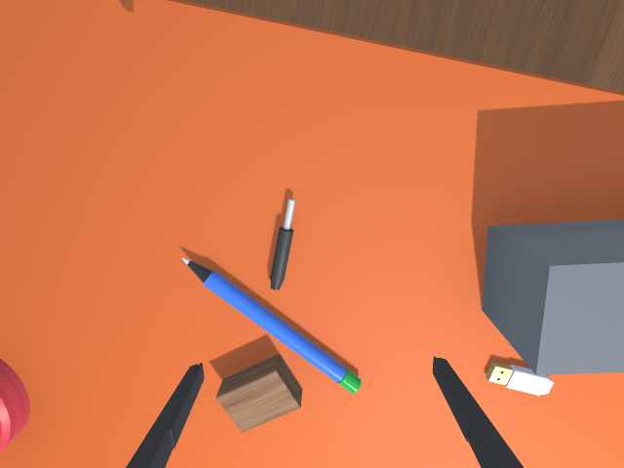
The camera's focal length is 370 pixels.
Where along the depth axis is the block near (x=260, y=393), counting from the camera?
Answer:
Approx. 22.9 cm.
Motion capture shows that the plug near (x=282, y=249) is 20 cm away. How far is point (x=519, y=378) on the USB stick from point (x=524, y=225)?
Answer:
Approx. 9.5 cm.
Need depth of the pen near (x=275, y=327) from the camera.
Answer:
Approx. 21.2 cm.
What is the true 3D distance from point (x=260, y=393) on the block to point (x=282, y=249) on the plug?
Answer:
Approx. 8.9 cm.
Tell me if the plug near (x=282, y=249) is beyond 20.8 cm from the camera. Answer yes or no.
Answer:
No.
